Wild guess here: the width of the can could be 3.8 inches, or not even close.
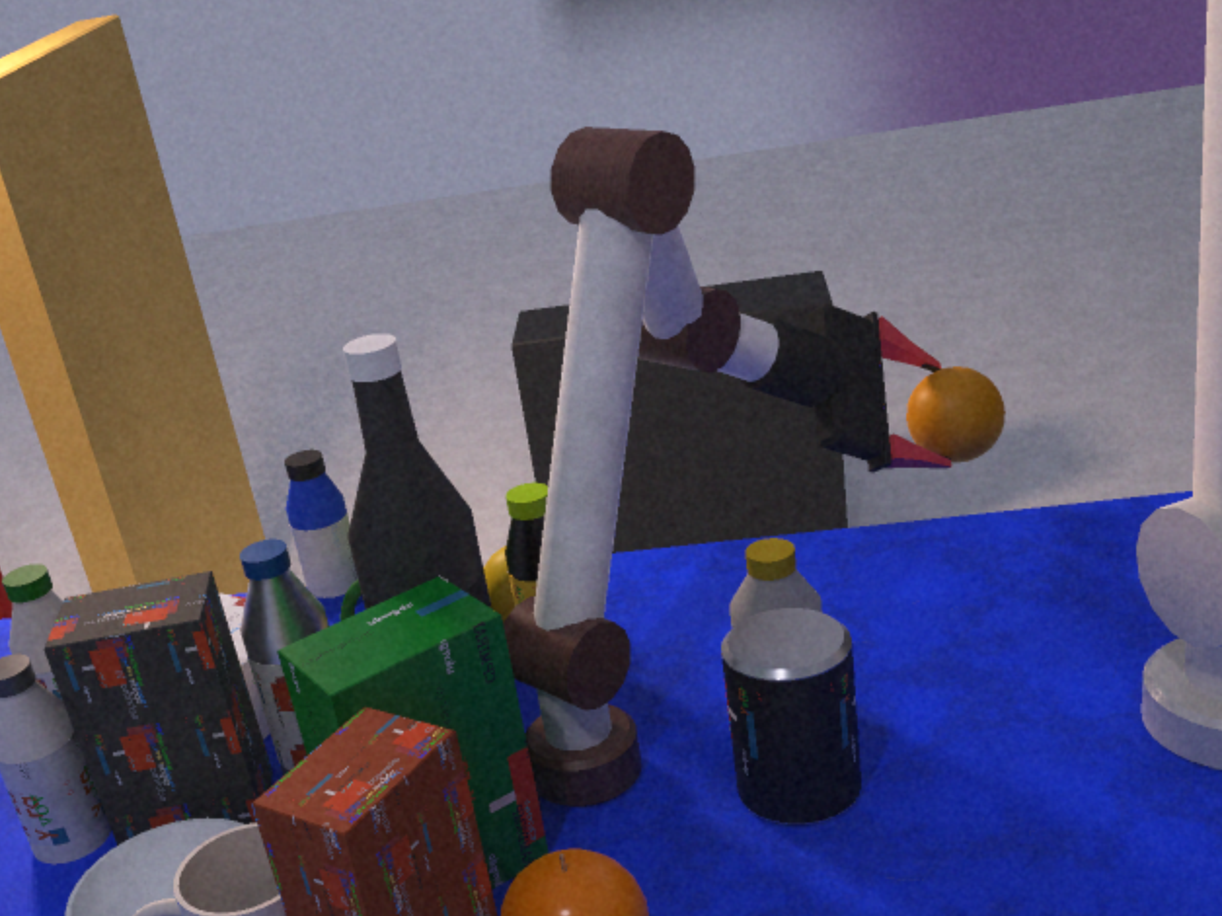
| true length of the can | 5 inches |
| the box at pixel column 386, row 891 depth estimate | 27.5 inches |
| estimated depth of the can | 32.6 inches |
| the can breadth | 2.8 inches |
